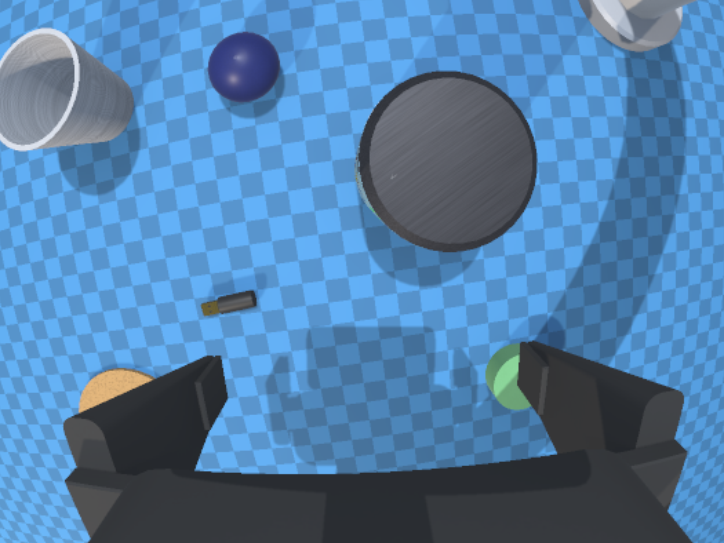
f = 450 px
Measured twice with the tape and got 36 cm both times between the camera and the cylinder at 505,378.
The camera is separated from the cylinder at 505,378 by 36 cm.
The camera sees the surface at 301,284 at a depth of 37 cm.
